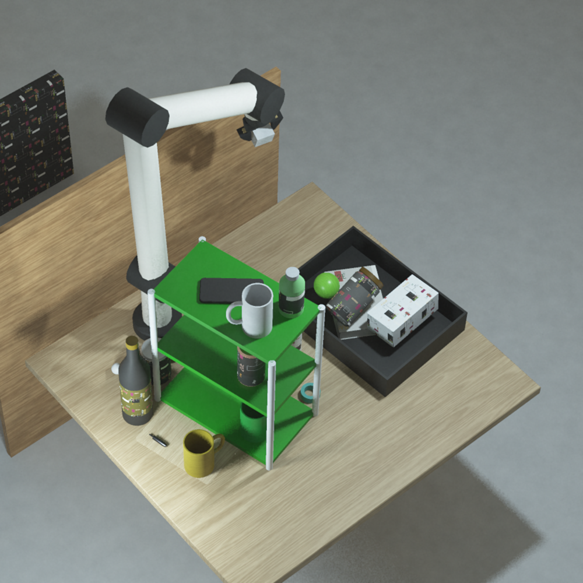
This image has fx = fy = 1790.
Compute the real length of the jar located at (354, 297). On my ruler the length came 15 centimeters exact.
15 centimeters
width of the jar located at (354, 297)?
Approx. 8 centimeters
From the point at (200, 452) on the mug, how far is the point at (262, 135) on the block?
Approx. 84 centimeters
